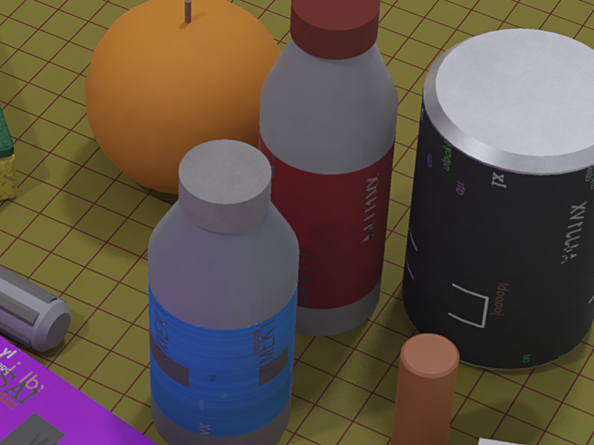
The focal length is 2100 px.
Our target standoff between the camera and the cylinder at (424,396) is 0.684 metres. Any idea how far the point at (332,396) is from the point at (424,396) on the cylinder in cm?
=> Around 6.3 centimetres.
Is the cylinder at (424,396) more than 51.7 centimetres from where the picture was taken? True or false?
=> true
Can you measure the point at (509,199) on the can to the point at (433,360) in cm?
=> They're about 6 centimetres apart.
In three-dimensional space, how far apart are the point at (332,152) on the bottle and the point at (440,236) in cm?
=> Just about 5.3 centimetres.
